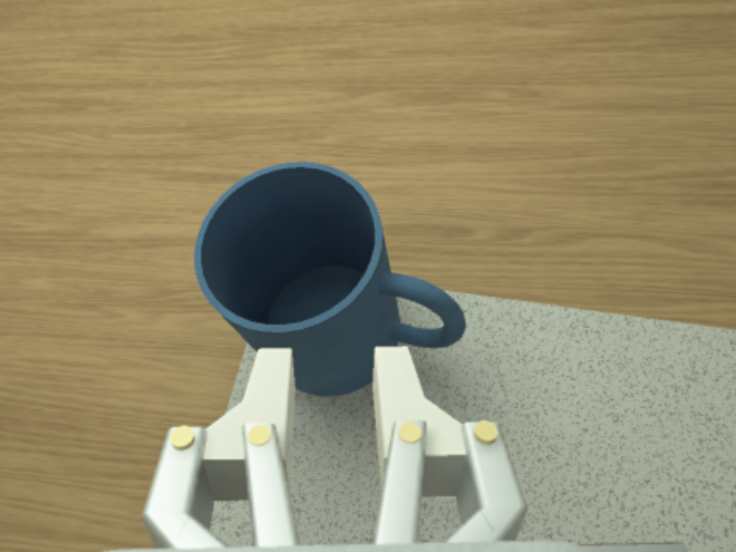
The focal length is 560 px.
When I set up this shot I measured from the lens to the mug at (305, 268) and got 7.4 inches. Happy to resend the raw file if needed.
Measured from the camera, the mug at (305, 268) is 7.4 inches away.
